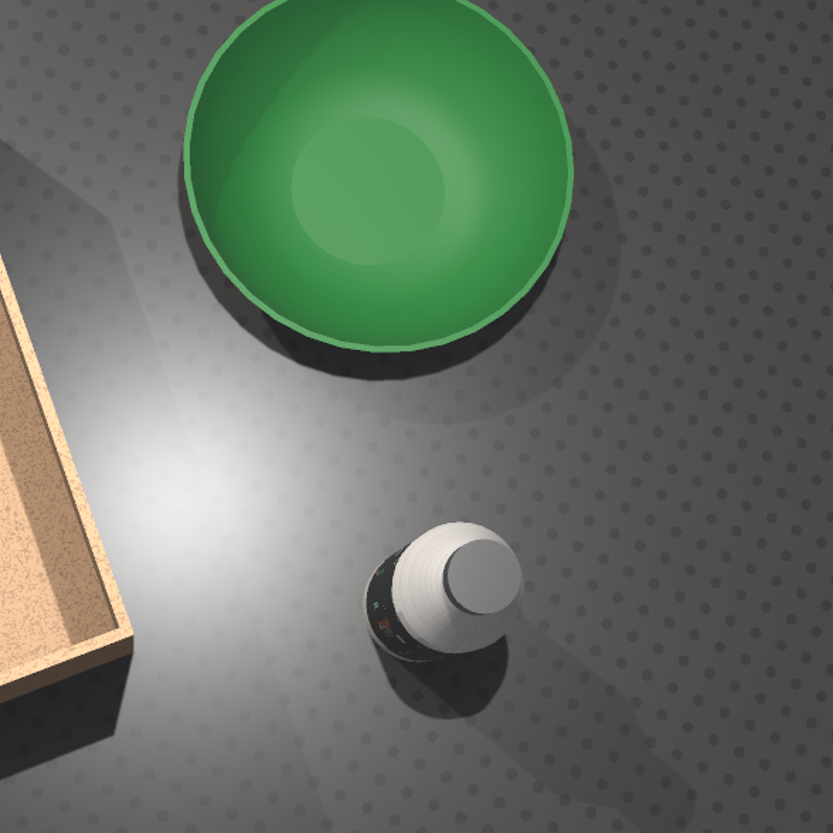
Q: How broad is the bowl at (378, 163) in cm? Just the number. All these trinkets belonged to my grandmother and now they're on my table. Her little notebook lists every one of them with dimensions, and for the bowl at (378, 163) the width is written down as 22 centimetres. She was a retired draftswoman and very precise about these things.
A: 22
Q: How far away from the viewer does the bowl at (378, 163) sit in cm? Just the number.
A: 108
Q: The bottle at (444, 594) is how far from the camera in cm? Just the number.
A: 85
